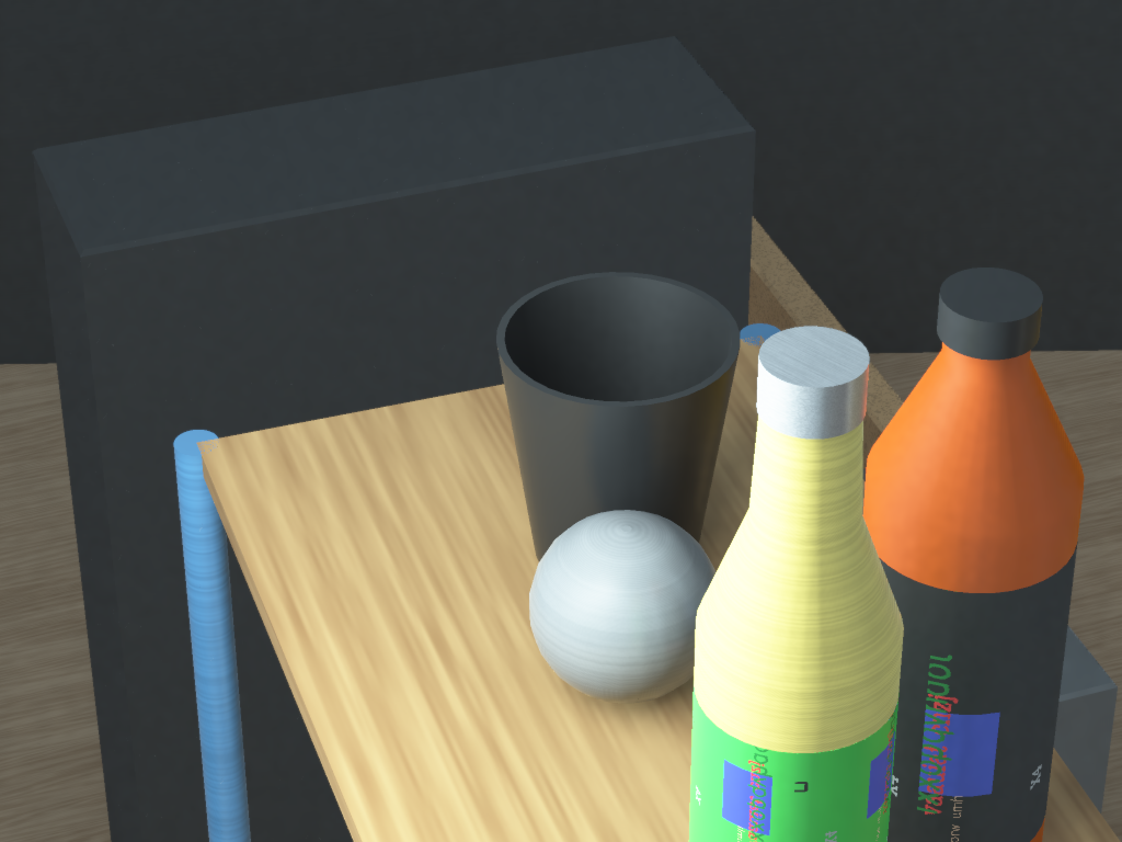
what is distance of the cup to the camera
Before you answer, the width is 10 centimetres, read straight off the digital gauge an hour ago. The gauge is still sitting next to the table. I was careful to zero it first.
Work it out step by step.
Real size = 10.0 cm (given)
Edge pixels: (512, 424), (728, 397)
Size in the image = √((728 - 512)² + (424 - 397)²) = 218 px
Focal length ≈ 3090 px
Distance from the camera = focal length × real size / size in the image = 3090 × 10.0 / 218 = 141.7 cm
